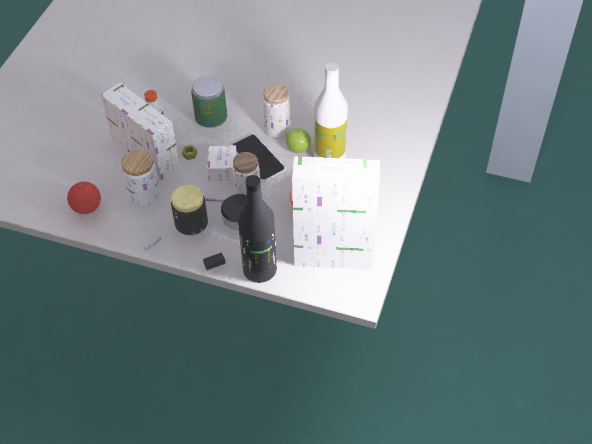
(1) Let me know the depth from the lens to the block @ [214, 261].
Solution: Approximately 2.01 m
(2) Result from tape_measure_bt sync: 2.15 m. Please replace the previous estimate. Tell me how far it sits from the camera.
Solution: 2.15 m
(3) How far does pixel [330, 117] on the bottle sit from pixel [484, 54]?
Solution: Approximately 2.06 m
